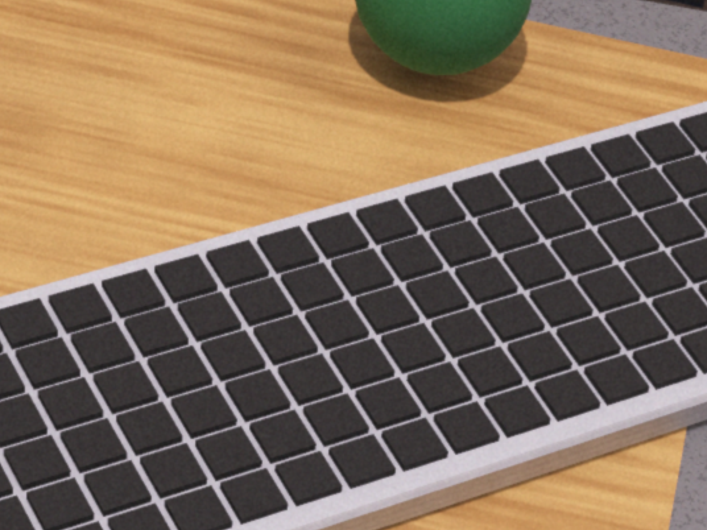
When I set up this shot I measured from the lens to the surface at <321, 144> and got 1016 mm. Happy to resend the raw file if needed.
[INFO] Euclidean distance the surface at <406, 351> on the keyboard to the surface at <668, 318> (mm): 93
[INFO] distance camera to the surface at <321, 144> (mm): 1016
